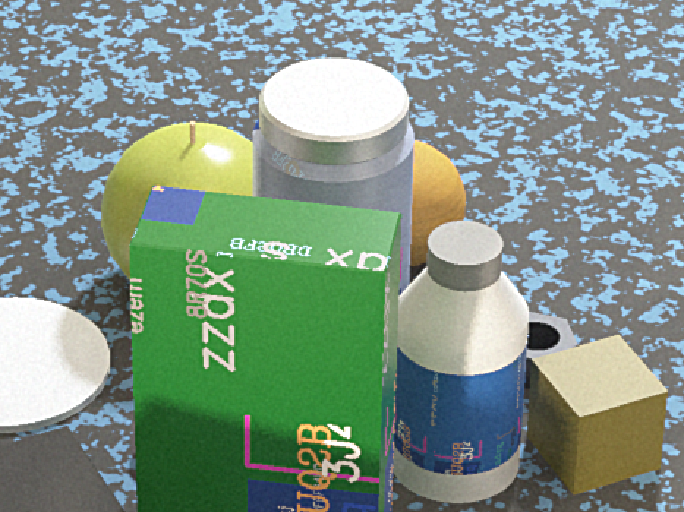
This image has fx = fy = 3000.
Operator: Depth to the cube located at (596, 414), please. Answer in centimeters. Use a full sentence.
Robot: The range from the camera to the cube located at (596, 414) is 122.1 cm.
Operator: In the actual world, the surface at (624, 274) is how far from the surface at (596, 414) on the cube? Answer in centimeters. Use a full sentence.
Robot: The Euclidean distance from the surface at (596, 414) on the cube to the surface at (624, 274) measures 15.8 cm.
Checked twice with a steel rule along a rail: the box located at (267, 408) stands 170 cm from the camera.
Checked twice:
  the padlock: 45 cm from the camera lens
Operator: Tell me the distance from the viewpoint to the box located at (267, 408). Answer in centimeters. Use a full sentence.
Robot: The distance between the lens and the box located at (267, 408) is 170 cm.
